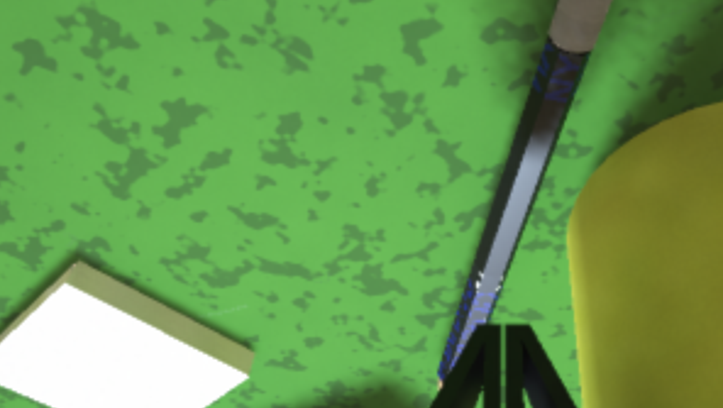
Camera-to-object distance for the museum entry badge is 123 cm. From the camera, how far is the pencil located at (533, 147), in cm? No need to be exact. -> 14
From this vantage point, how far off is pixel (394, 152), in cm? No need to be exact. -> 16
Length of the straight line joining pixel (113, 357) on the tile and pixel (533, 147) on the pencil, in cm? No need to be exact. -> 12
